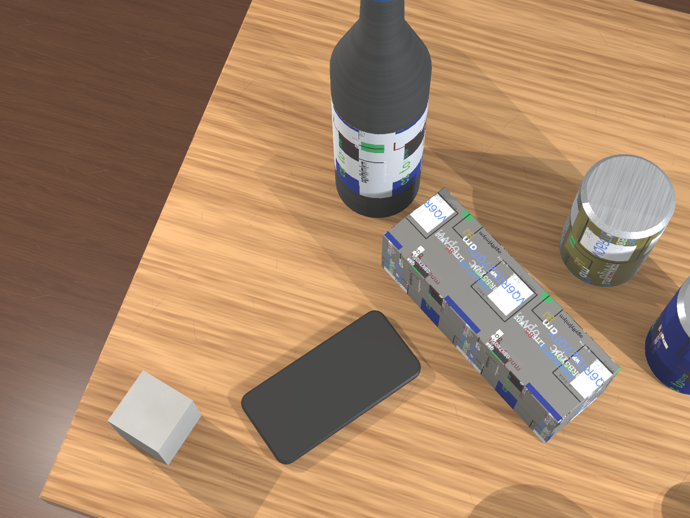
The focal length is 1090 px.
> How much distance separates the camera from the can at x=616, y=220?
83.9 centimetres.
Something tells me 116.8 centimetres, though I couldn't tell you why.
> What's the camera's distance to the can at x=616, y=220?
83.9 centimetres.
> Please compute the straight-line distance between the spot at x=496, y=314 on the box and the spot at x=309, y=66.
32.2 centimetres.
